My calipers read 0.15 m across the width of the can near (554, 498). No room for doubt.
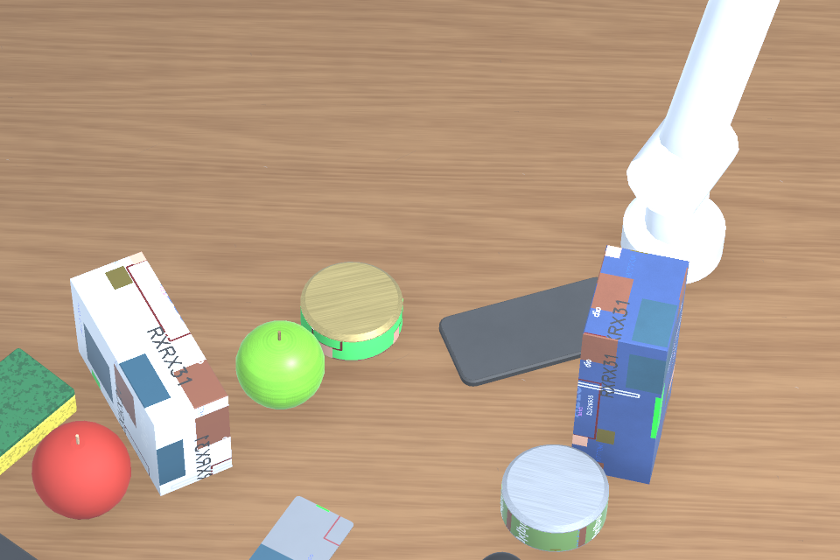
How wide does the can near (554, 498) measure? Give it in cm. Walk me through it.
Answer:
Physical span ≈ 15.0 cm (from the question)
No estimate is needed, so the answer is 15.0 cm.
